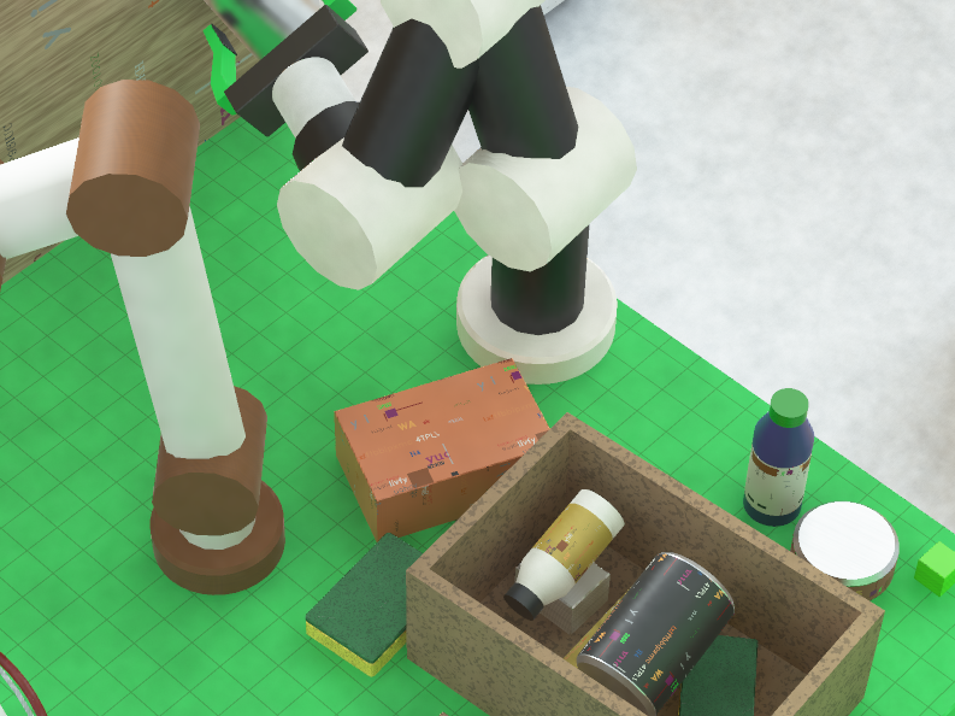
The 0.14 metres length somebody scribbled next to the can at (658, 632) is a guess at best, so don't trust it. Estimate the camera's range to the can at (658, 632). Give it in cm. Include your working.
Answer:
Actual span ≈ 11.5 cm
Edges: (612, 691), (705, 570)
Span in the image = √((705 - 612)² + (691 - 570)²) = 153 px
Focal length ≈ 2620 px
Depth = focal length · actual span / span in the image = 2620 · 11.5 / 153 = 196.9 cm
